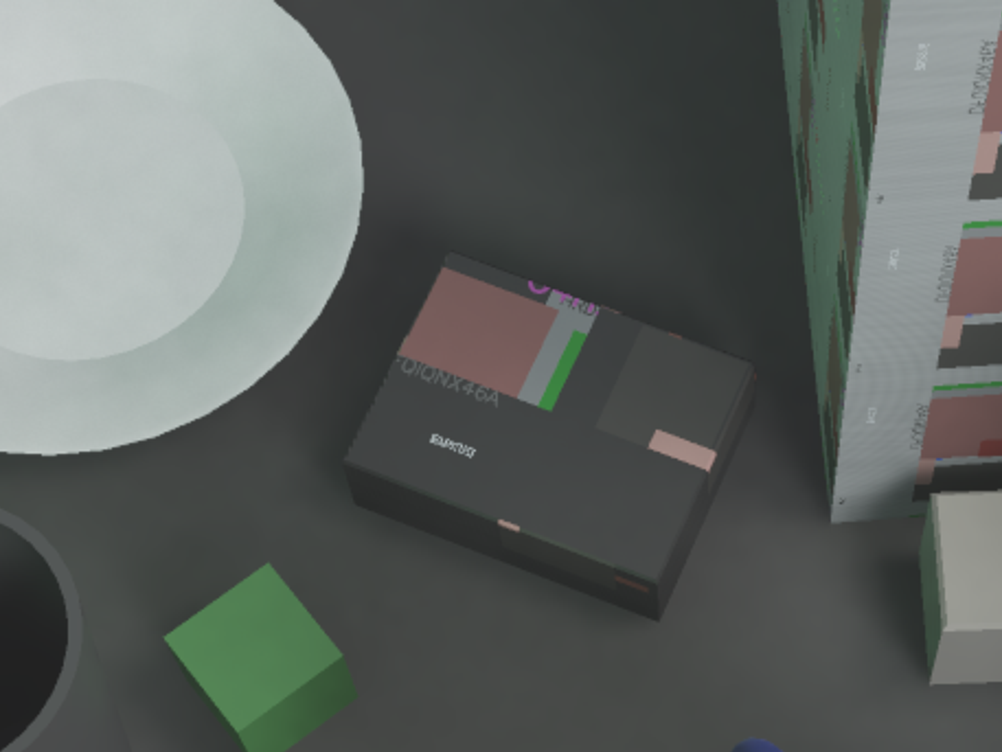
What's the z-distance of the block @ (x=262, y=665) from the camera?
65 centimetres

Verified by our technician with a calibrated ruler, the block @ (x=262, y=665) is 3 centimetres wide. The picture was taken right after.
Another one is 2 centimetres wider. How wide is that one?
5 centimetres

